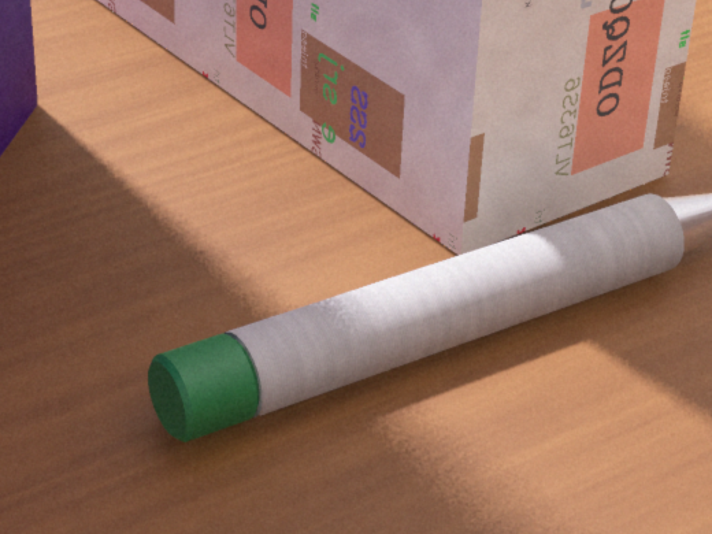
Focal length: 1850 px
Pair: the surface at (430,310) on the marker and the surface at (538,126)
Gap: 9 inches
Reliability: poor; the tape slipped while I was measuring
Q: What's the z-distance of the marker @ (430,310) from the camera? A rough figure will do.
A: That's 13 inches.
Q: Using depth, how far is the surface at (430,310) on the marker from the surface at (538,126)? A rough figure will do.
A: Somewhere around 2 inches.
